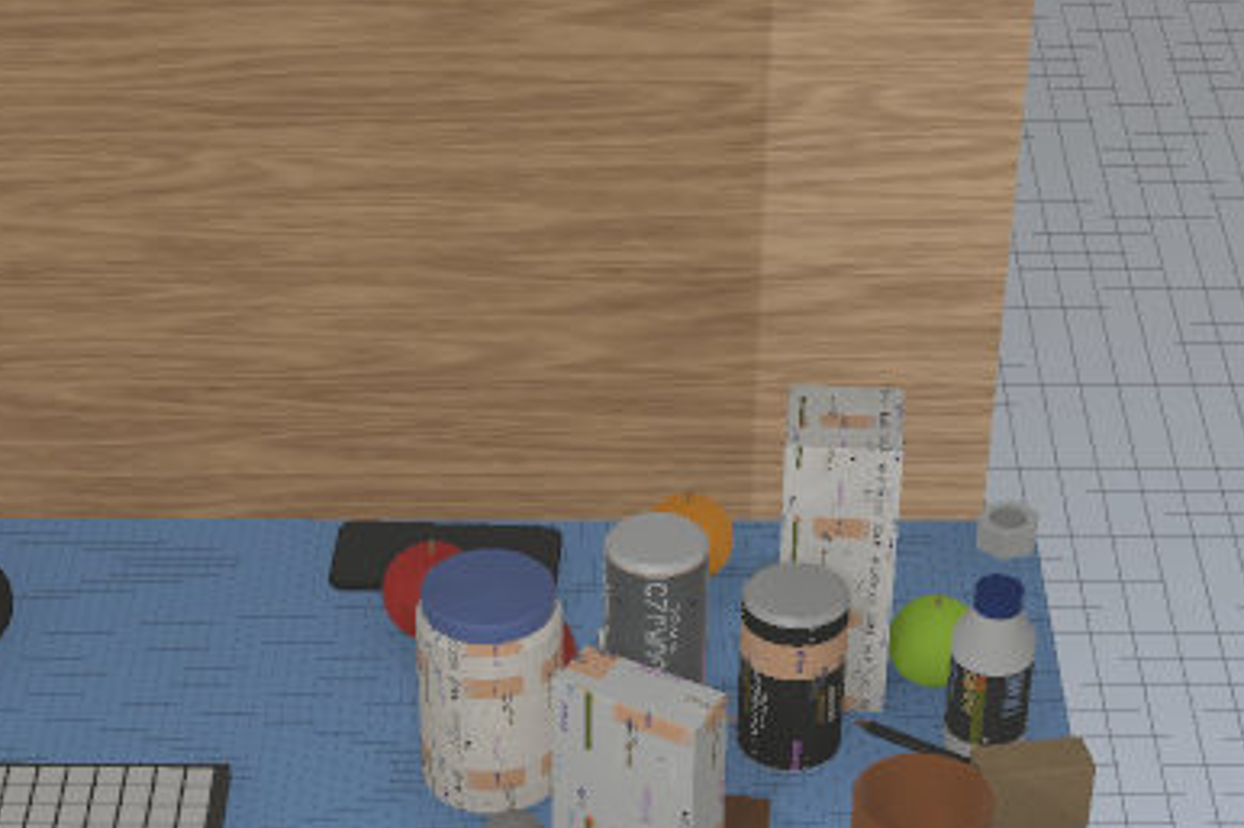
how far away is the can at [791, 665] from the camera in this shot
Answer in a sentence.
The can at [791, 665] sits about 183 centimeters away.
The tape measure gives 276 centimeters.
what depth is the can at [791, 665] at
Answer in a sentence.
You said it's 276 centimeters.
